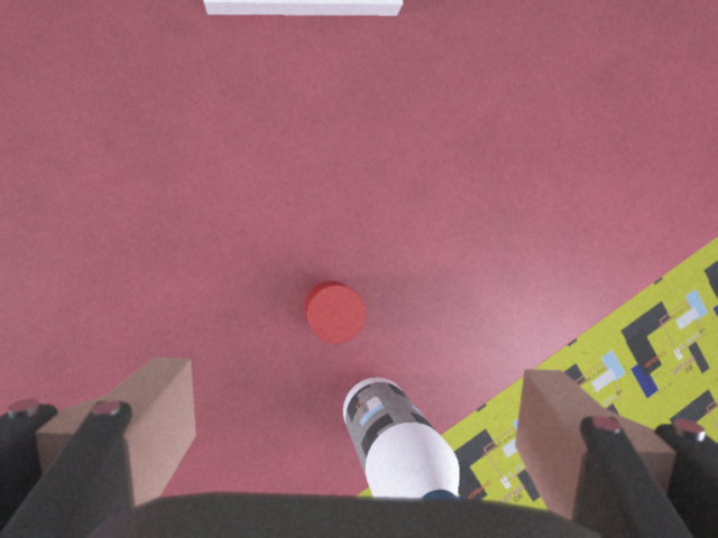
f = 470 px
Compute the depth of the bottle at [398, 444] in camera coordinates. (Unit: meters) It's roughly 0.297 metres from the lens.
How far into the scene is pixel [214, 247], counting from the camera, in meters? Pixel [214, 247] sits about 0.399 metres away.
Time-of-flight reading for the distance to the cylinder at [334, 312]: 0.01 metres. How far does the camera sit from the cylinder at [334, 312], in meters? I think there's been a mix-up: it looks like 0.374 metres, not 0.01 metres.
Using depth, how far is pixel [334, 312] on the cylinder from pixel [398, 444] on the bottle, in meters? ~0.117 metres
